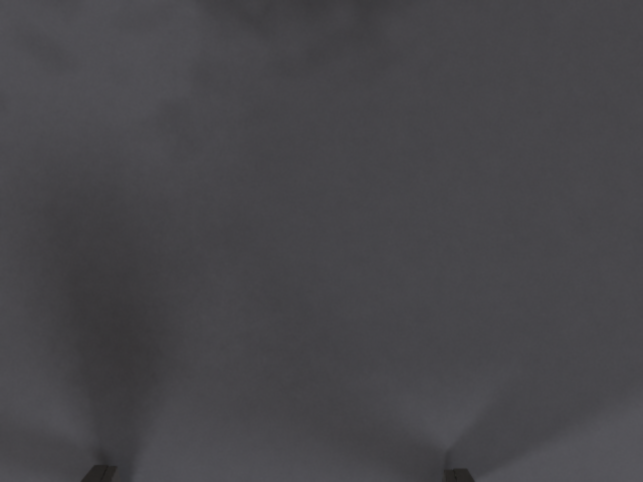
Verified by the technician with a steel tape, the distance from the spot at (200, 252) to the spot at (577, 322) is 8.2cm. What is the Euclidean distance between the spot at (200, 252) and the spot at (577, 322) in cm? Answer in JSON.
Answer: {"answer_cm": 8.2}
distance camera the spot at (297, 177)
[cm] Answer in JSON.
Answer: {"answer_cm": 9.9}
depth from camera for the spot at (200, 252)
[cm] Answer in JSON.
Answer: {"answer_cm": 10.6}
